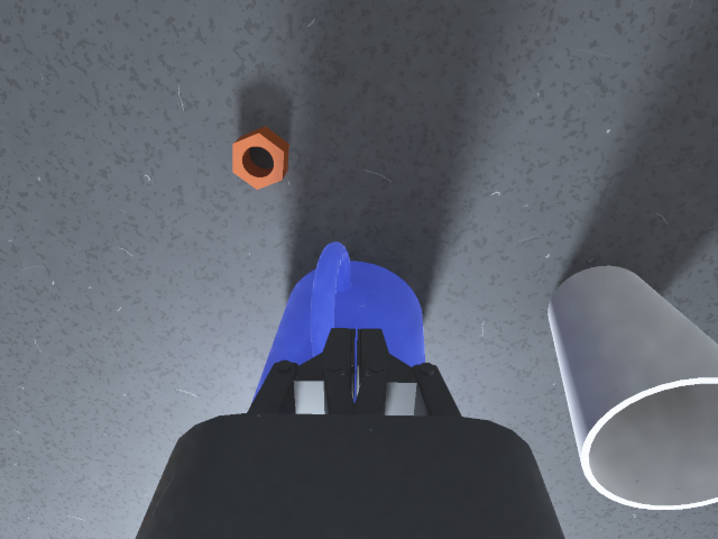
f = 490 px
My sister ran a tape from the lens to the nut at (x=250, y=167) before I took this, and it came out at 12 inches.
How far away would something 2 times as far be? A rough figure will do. That would be 24 inches.
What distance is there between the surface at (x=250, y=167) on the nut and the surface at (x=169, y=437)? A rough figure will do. 11 inches
